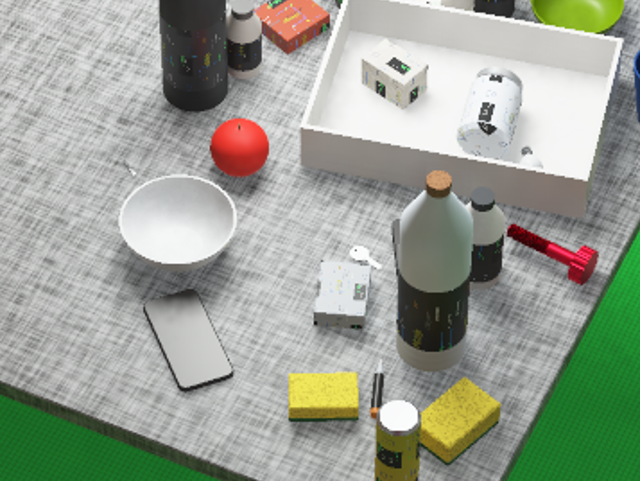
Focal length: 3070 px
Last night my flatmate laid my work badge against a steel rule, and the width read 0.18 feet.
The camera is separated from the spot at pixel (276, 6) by 13.8 feet.
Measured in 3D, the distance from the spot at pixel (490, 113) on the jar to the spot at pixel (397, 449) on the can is 1.9 feet.
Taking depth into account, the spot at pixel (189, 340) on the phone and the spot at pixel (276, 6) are 1.9 feet apart.
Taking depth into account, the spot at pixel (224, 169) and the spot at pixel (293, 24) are 0.9 feet apart.
